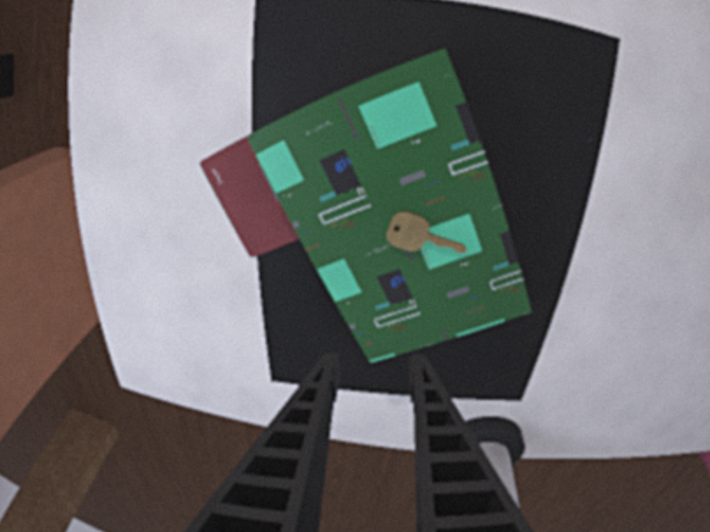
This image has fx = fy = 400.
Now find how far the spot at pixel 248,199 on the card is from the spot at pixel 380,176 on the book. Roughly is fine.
11 centimeters.
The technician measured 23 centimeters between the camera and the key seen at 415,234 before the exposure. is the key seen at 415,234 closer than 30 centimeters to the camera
Yes.
